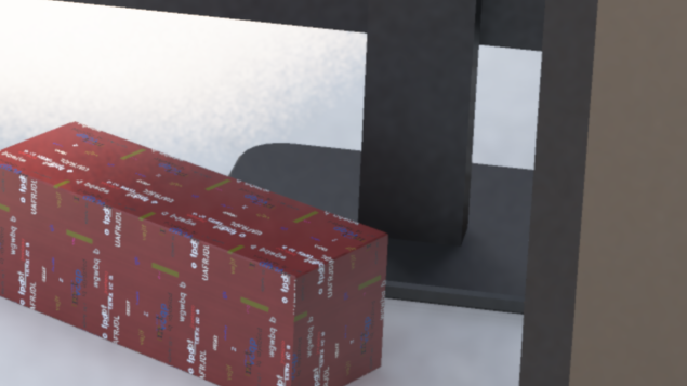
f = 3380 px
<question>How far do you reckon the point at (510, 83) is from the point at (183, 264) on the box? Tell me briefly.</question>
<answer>They're about 1.4 feet apart.</answer>
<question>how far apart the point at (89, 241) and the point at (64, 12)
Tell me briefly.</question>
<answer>It's about 1.5 feet.</answer>
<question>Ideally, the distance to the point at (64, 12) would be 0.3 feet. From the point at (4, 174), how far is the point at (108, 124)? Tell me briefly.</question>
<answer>Roughly 0.8 feet in a straight line.</answer>
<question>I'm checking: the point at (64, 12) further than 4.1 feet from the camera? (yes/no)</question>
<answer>Yes.</answer>
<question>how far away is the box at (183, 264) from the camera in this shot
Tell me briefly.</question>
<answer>That's 5.3 feet.</answer>
